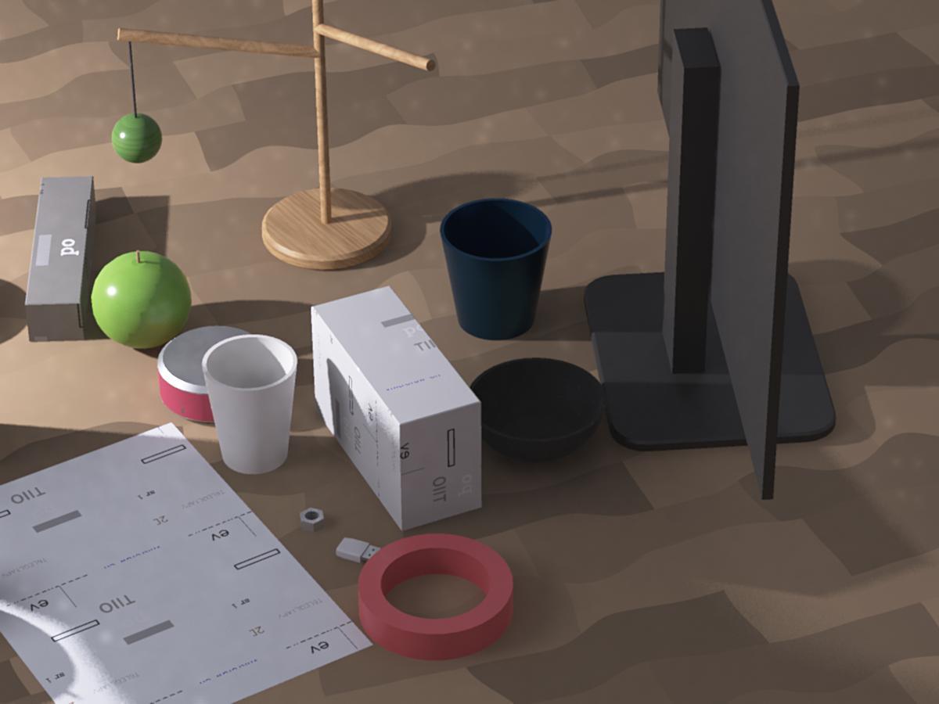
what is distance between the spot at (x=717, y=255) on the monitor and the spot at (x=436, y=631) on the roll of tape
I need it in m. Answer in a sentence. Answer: In the real scene, the spot at (x=717, y=255) on the monitor and the spot at (x=436, y=631) on the roll of tape are separated by 0.37 meters, point to point.
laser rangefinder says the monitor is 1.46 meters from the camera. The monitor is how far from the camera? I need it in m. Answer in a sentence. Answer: The monitor has a depth from the camera of 1.46 meters.
